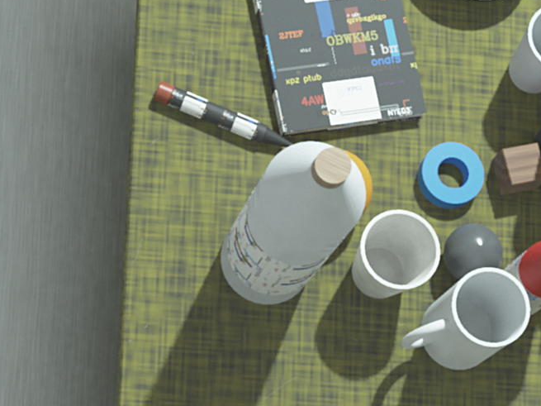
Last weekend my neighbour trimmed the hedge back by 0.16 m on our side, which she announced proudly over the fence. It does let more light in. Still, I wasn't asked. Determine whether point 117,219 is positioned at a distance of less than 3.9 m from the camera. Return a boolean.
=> true
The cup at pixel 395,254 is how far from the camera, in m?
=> 1.8 m
